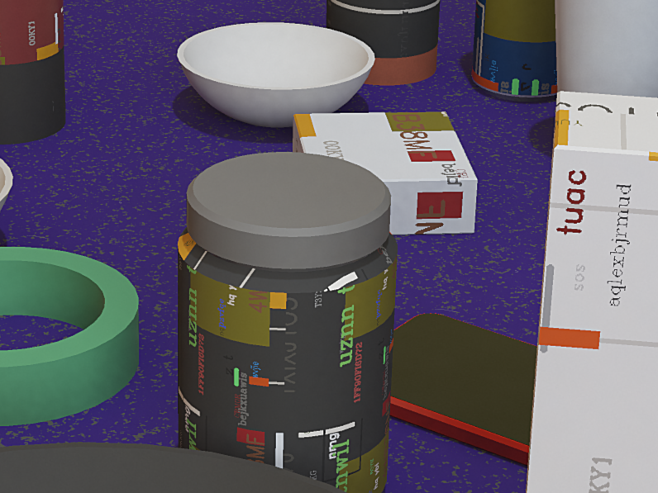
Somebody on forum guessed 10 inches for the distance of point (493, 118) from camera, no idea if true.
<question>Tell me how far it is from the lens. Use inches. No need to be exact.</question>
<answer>The range from the camera to point (493, 118) is 41 inches.</answer>
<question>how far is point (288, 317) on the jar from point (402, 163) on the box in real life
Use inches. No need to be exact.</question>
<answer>The Euclidean distance from point (402, 163) on the box to point (288, 317) on the jar measures 11 inches.</answer>
